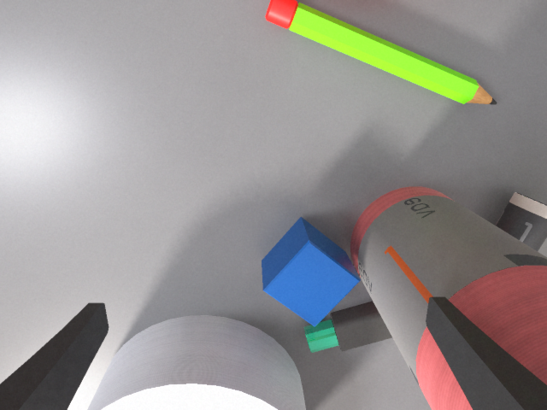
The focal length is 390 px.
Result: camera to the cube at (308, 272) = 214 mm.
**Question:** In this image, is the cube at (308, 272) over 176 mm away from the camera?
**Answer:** Yes.

